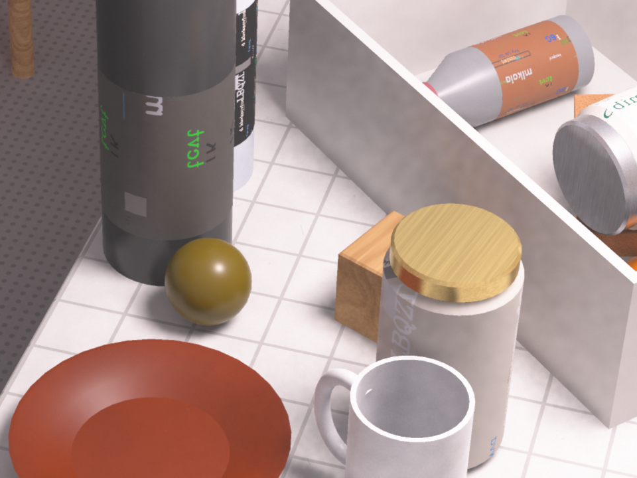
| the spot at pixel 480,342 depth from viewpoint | 1.27 metres |
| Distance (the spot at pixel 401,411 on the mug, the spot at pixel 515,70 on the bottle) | 0.38 metres |
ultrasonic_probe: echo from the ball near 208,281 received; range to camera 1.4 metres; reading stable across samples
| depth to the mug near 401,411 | 1.29 metres |
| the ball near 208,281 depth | 1.4 metres |
